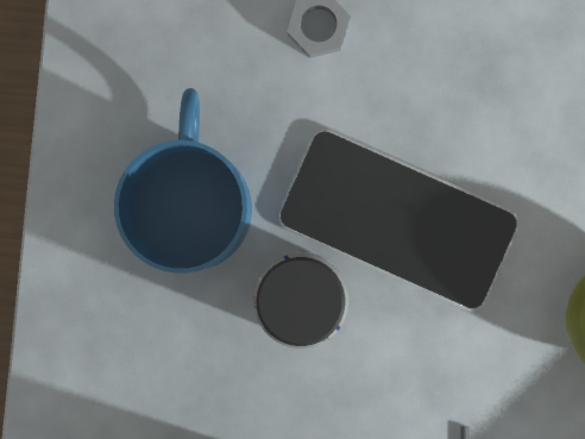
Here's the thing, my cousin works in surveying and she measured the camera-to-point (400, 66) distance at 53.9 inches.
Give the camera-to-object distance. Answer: 53.9 inches.
